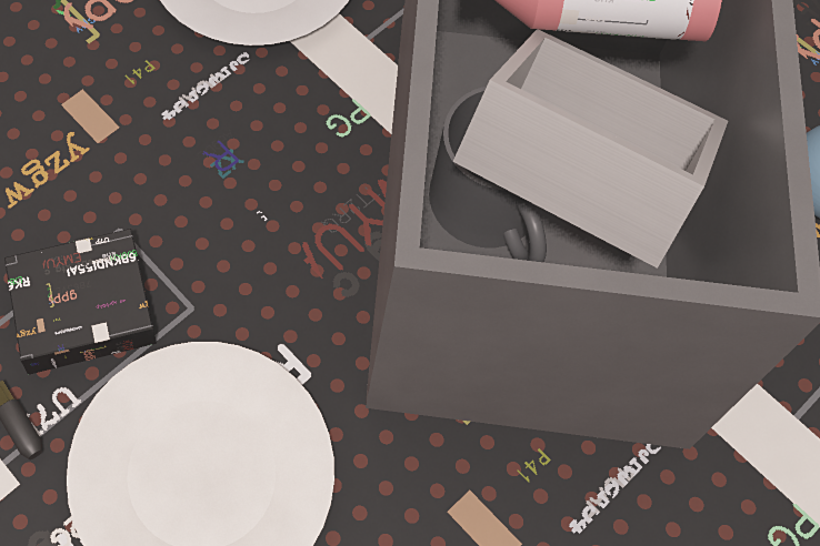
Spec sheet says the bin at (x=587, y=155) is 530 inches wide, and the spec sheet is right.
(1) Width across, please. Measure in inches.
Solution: 530 inches can't be right. It looks like about 4.7 inches.
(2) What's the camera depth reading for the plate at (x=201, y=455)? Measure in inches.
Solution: Estimated at 29.9 inches.
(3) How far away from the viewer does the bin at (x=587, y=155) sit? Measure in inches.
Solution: I'd estimate 25.3 inches.
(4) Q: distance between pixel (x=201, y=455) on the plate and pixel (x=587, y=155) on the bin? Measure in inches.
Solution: The distance is about 11.9 inches.
